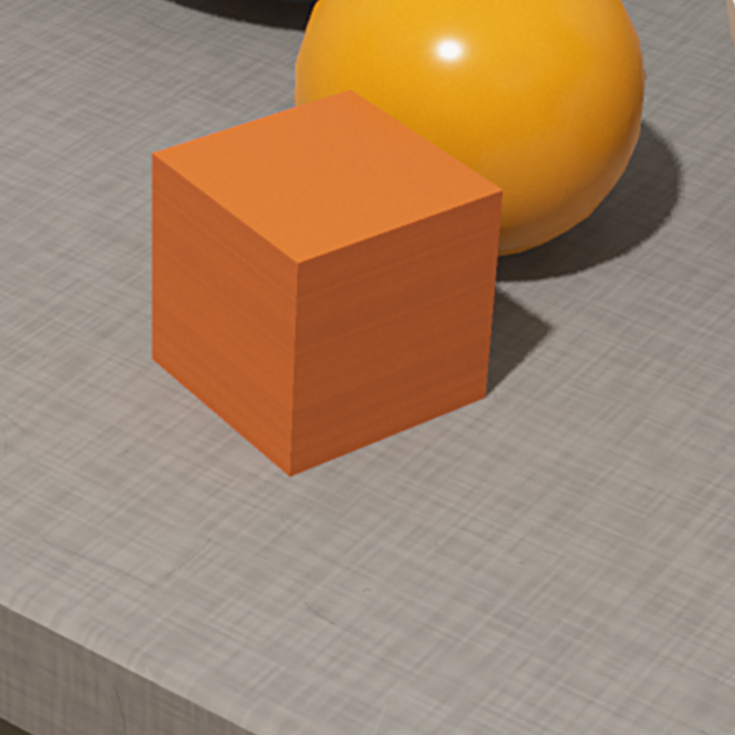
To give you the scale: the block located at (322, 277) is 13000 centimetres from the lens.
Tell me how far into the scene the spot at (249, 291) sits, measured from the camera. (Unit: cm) About 46.2 centimetres
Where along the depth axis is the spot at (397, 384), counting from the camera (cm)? About 47.8 centimetres
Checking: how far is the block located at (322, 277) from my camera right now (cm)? I think there's been a mix-up: it looks like 45.2 centimetres, not 13000 centimetres.
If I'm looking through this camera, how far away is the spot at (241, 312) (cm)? About 46.7 centimetres
